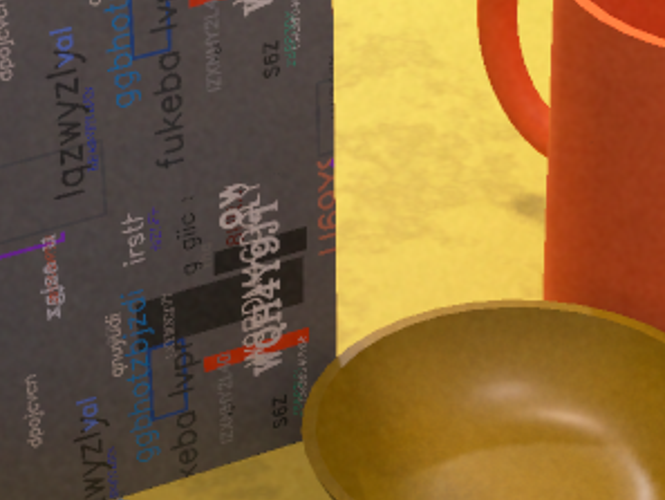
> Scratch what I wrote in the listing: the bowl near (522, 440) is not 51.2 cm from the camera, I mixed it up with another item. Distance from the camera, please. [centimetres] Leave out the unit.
70.2
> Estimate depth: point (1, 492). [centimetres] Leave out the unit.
67.5
